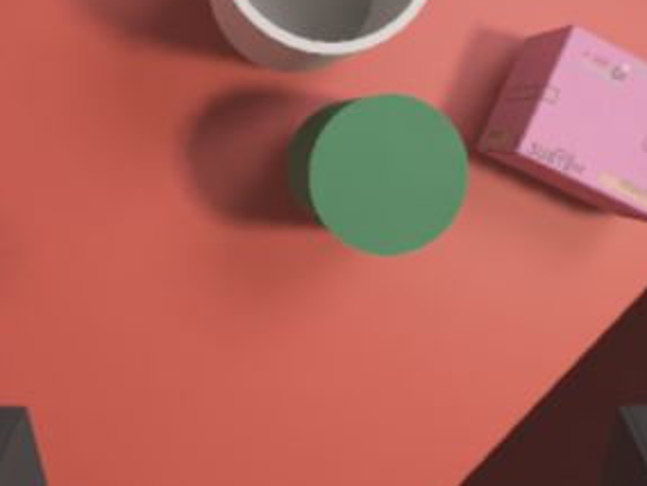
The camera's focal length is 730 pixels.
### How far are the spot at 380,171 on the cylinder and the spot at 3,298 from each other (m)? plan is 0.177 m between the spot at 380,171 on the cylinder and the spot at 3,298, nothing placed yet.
Approximately 0.153 m.

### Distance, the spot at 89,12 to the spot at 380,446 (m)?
Approximately 0.209 m.

